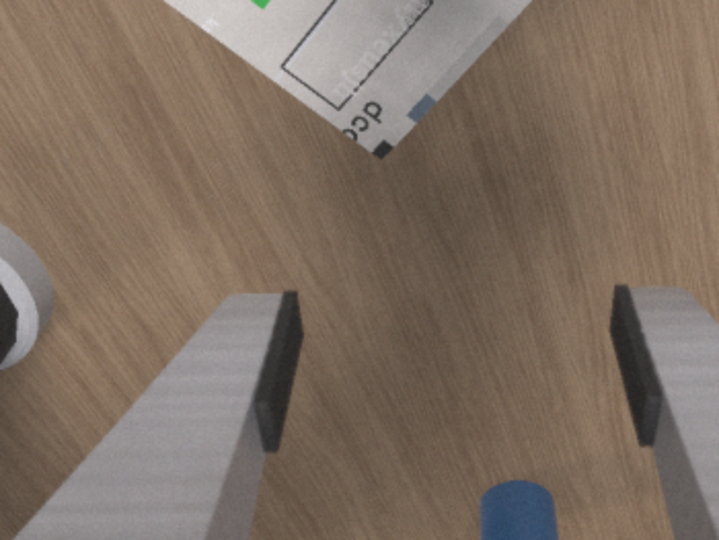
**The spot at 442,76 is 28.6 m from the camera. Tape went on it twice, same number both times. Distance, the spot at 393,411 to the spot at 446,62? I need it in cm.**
21.2 cm

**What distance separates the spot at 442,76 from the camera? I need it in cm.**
I think there's been a mix-up: it looks like 28.6 cm, not 28.6 m.

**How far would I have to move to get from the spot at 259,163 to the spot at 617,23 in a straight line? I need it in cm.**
16.1 cm

